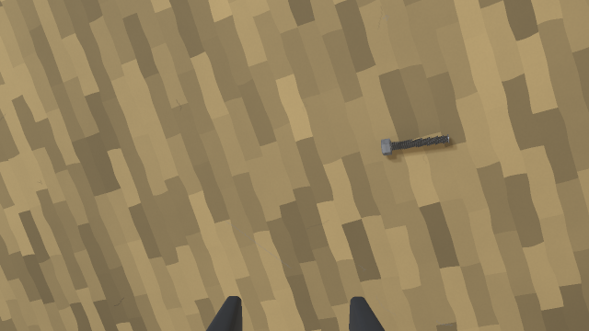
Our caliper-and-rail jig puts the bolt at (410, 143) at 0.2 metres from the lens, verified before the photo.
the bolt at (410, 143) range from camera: 0.2 metres.
